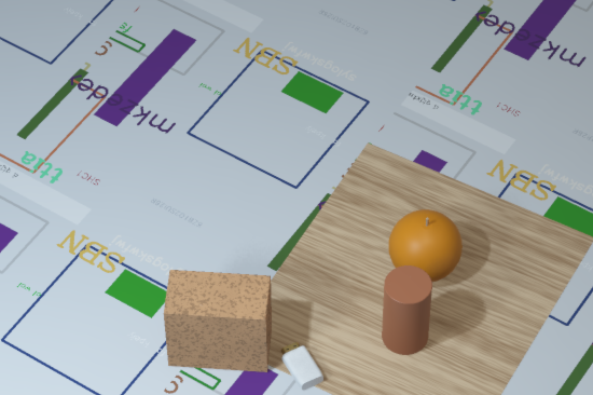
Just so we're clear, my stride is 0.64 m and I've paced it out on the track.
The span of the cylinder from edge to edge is 0.04 m.
